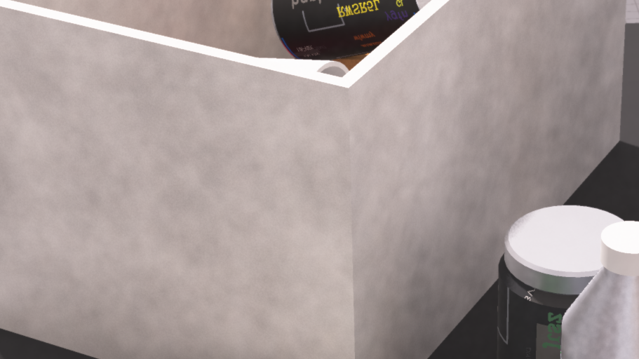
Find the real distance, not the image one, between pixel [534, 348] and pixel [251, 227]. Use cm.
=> 16.7 centimetres
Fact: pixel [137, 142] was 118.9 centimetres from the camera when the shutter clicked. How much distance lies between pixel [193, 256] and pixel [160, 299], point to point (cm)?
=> 4.3 centimetres
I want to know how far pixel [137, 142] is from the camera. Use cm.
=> 118.9 centimetres
